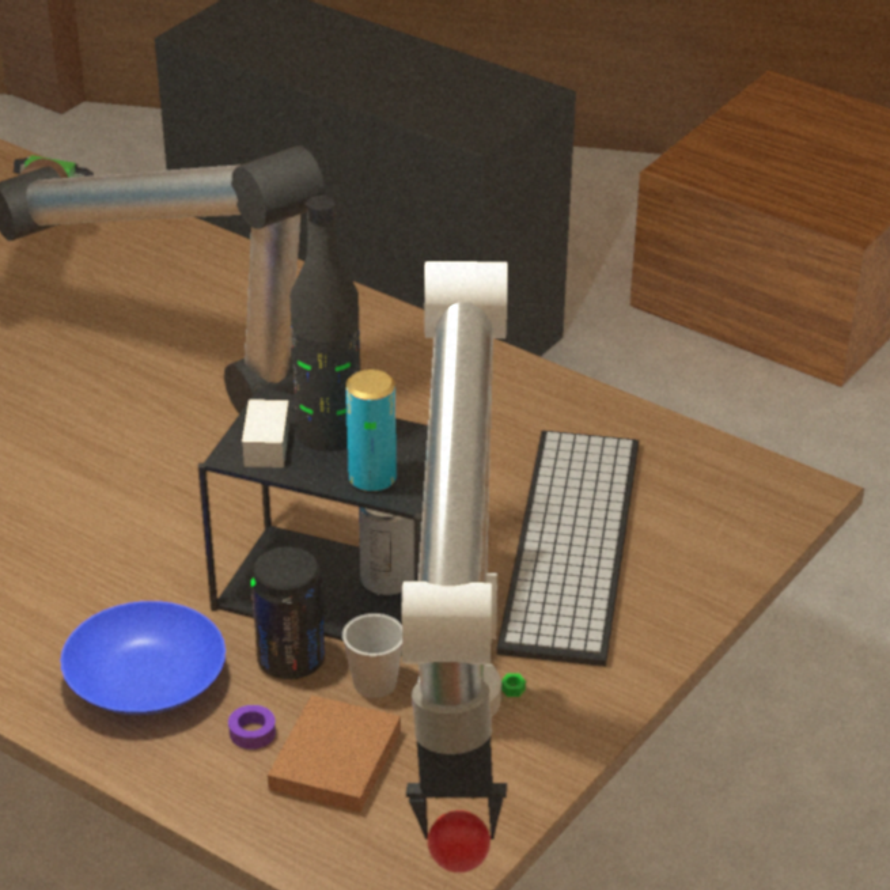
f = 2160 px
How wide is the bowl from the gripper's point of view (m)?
0.19
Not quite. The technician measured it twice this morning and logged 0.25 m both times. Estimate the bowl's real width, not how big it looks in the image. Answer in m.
0.25
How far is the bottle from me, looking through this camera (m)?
3.18
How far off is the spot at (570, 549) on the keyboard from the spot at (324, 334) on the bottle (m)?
0.63
